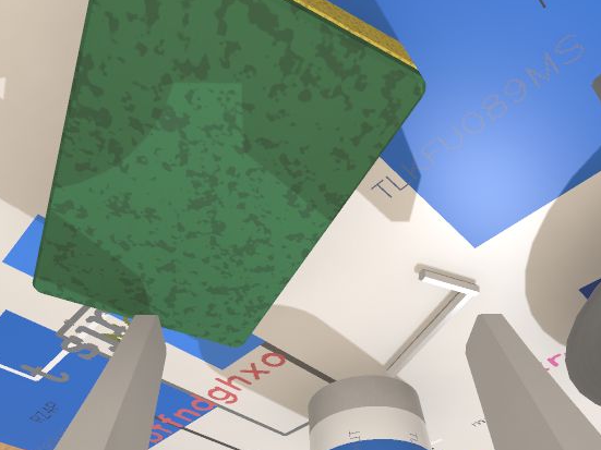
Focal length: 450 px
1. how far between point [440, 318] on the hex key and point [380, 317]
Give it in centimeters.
about 2.3 centimeters
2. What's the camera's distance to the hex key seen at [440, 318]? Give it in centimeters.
about 17.3 centimeters
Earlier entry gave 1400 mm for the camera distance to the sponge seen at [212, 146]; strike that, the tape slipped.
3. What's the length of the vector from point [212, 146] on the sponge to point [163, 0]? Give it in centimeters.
about 3 centimeters
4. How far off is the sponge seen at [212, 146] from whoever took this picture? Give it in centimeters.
about 10 centimeters
